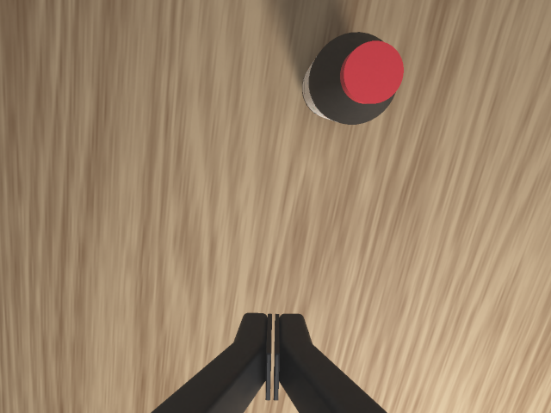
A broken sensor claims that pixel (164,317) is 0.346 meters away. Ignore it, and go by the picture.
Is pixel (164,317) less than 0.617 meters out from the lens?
Yes.

